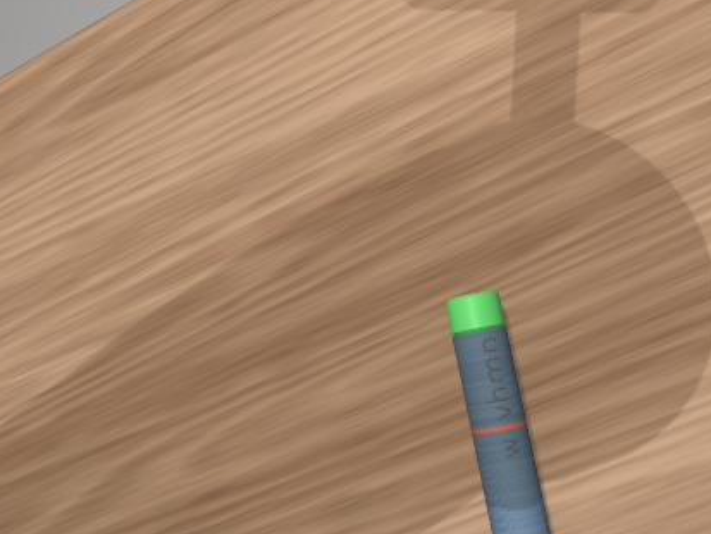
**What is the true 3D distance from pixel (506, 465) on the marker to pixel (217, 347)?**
112 mm.

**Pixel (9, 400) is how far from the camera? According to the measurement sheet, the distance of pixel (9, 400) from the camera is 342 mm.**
342 mm.

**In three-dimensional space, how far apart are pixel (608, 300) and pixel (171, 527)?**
173 mm.

